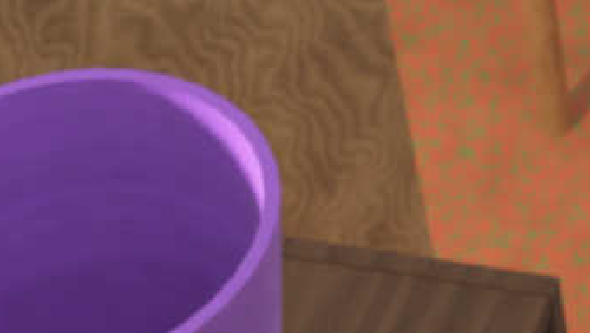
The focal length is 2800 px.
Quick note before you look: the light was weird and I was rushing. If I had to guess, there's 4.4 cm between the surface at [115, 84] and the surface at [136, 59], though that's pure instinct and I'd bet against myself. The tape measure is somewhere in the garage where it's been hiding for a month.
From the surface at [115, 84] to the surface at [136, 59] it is 63.1 cm.
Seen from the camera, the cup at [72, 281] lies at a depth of 57.4 cm.
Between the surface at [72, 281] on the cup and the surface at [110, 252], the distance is 1.1 cm.
